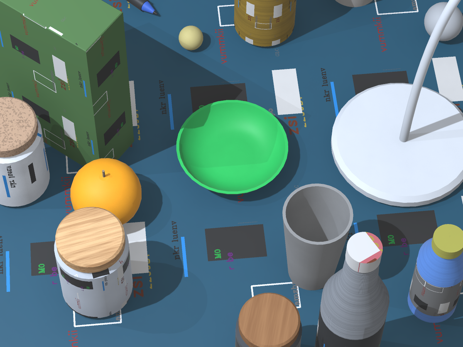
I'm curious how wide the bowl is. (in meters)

0.12

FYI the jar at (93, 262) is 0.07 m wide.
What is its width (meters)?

0.07

